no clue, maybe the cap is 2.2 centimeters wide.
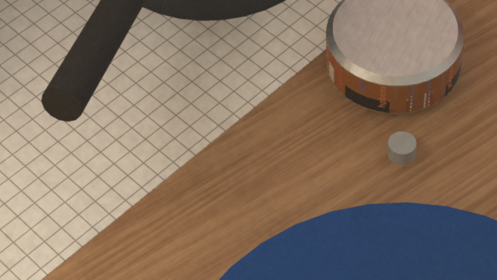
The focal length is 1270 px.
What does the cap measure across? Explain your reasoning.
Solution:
Depth ≈ 74.8 cm
Endpoints: (387, 148), (415, 148)
Apparent size = 415 − 387 = 28 px
Actual size = depth × apparent size / focal length = 74.8 × 28 / 1270 = 1.6 cm
